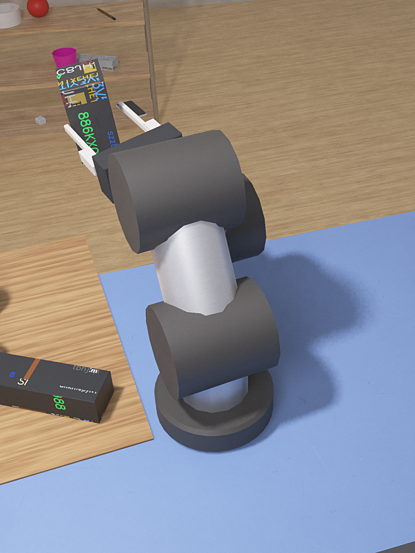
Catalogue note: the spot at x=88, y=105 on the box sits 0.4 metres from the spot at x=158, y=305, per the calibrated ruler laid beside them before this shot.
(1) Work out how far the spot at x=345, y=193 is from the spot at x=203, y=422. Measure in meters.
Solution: 1.626 metres
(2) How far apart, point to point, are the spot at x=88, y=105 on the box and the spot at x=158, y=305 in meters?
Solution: 0.4 metres
